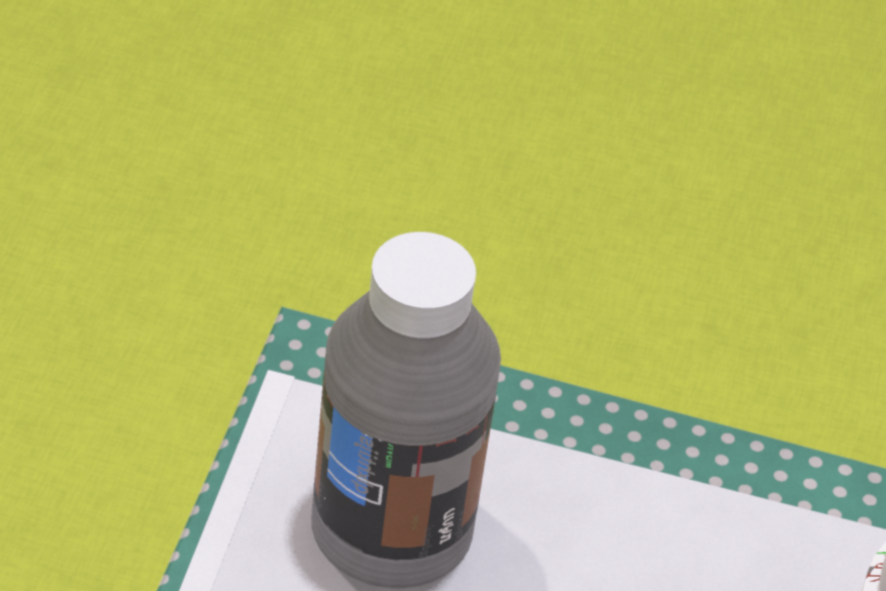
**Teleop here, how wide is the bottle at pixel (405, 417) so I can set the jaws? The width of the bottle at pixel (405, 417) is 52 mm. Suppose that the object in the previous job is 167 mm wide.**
52 mm

